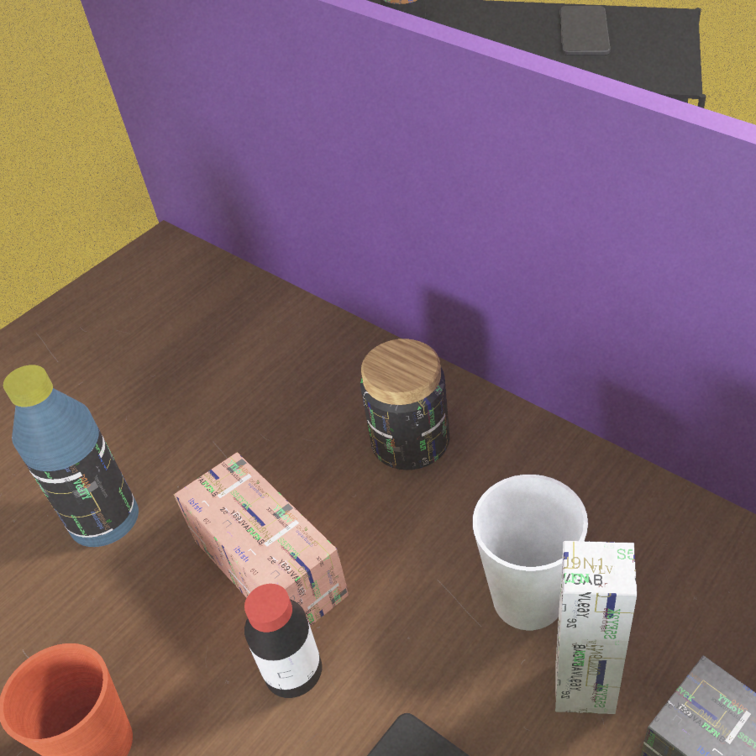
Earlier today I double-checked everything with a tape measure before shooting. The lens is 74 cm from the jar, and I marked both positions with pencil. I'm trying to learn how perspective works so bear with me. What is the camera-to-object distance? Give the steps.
Depth = 74.0 cm (as stated)
So the depth is 74.0 cm.
